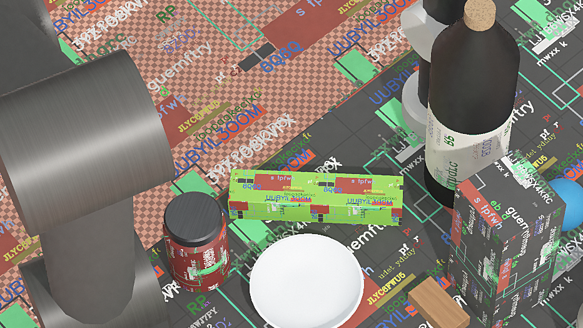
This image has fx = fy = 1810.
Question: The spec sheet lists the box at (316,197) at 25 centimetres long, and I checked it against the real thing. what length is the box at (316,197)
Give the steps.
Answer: True span = 25.0 cm (as stated)
Answer: 25.0 cm
